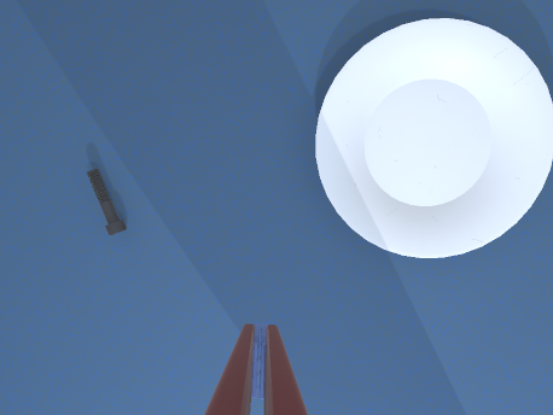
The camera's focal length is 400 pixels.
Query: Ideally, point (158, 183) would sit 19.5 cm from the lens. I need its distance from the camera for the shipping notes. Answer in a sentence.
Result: Measured from the camera, point (158, 183) is 26.4 cm away.
